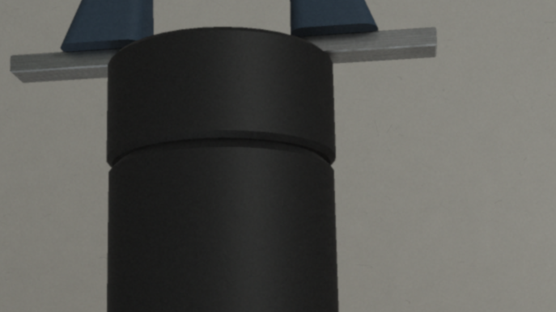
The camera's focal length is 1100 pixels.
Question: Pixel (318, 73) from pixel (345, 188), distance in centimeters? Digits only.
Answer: 86.4

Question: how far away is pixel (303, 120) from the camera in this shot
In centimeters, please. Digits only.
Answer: 31.7

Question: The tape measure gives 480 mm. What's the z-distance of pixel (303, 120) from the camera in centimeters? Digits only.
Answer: 48

